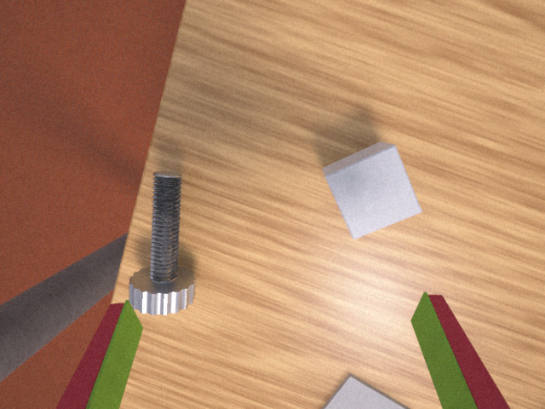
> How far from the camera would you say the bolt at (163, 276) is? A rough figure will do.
19 cm or so.
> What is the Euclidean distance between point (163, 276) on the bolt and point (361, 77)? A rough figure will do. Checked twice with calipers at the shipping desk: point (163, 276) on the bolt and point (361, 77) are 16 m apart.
It looks closer to 16 cm, so I'd double-check that 16 m.
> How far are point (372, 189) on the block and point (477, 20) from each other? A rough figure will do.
The distance is about 10 cm.
